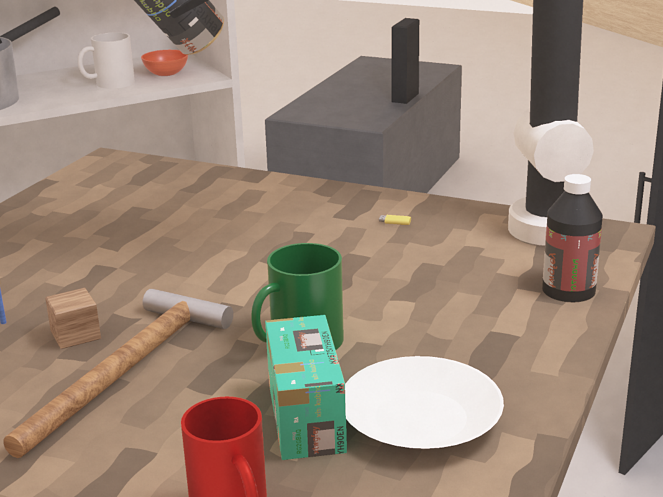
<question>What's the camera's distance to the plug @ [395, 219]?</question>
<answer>147.5 cm</answer>
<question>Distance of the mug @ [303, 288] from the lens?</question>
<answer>112.5 cm</answer>
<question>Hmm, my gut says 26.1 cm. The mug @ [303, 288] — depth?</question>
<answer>112.5 cm</answer>
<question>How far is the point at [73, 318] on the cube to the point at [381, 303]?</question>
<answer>36 cm</answer>
